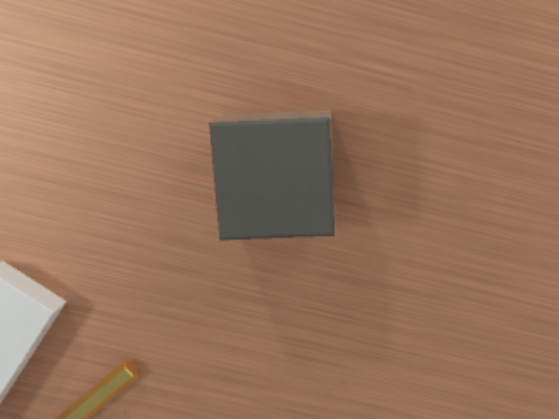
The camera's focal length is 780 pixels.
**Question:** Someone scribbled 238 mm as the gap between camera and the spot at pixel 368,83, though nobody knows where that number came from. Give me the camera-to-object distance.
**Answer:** Seen from the camera, the spot at pixel 368,83 lies at a depth of 276 mm.

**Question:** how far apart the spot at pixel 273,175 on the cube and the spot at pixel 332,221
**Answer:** From the spot at pixel 273,175 on the cube to the spot at pixel 332,221 it is 24 mm.

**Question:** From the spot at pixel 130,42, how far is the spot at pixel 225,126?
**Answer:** In the real scene, the spot at pixel 130,42 and the spot at pixel 225,126 are separated by 58 mm, point to point.

